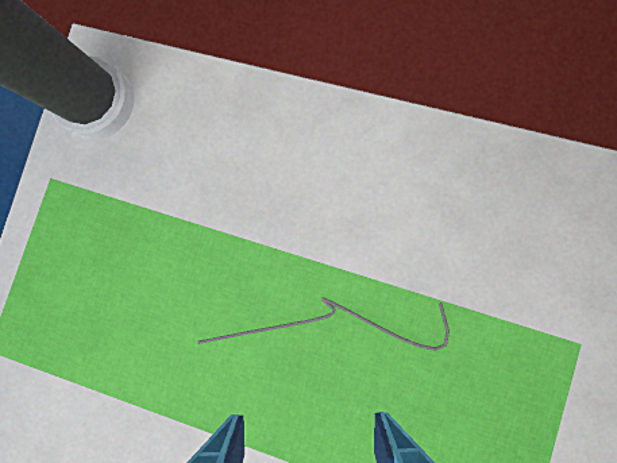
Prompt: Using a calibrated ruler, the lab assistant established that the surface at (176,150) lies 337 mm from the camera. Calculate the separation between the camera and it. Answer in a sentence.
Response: It's 337 mm.

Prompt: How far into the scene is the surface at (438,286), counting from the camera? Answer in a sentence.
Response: That's 296 mm.

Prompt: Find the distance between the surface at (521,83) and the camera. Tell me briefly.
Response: 922 mm from the camera.

